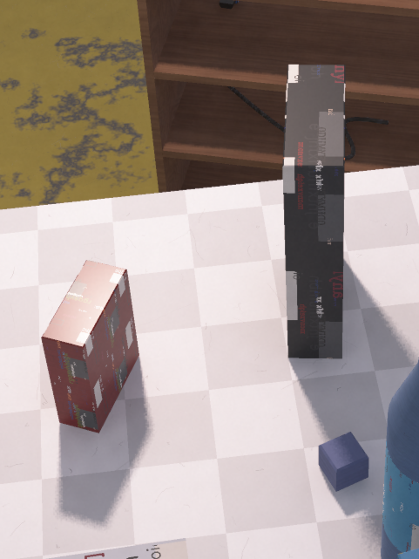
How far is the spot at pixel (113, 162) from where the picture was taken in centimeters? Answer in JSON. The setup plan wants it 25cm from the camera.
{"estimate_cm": 231}

